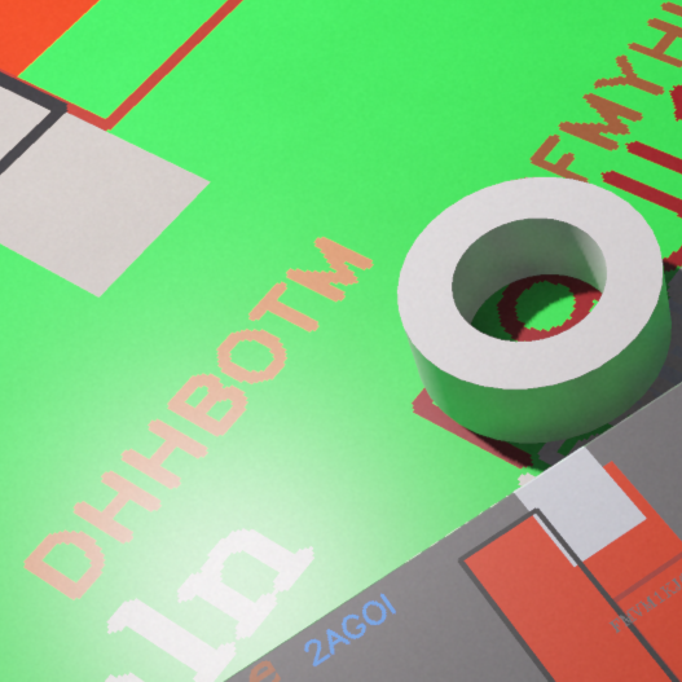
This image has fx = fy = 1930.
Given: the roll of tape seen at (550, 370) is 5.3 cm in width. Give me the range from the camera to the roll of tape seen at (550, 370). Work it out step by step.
Physical size: about 5.3 cm (given)
Edges: (405, 332), (665, 288)
Apparent size = sqrt((665 - 405)^2 + (332 - 288)^2) = 264 px
Depth = focal length * physical size / apparent size = 1930 * 5.3 / 264 = 38.7 cm
